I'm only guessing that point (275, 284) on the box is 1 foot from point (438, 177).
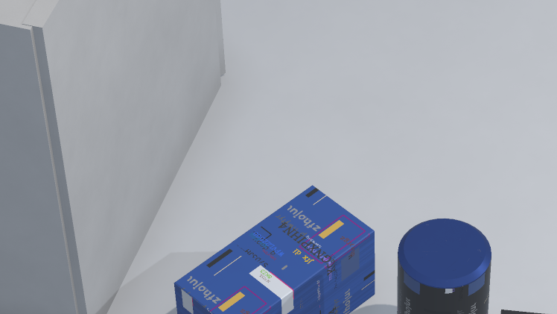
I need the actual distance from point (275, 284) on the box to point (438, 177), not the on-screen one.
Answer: Somewhere around 0.8 feet.
